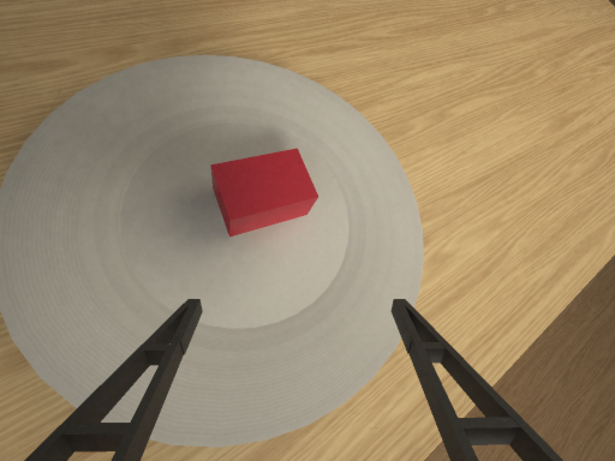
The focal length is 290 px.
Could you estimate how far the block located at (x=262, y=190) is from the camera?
170 mm
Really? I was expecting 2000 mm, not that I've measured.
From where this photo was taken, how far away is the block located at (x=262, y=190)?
170 mm
